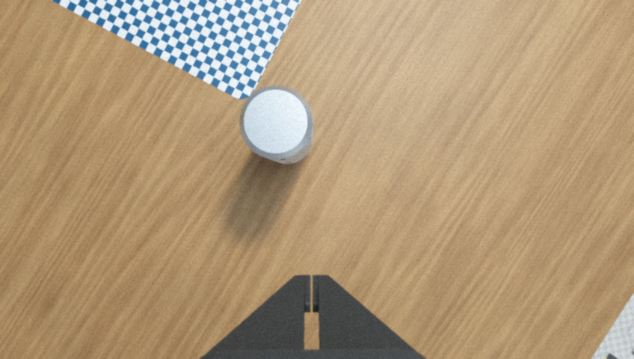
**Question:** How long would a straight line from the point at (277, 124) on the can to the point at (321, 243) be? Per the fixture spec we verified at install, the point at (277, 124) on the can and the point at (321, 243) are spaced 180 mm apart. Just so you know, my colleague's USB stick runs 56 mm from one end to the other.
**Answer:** 180 mm.

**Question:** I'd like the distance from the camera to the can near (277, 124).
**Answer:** 298 mm.

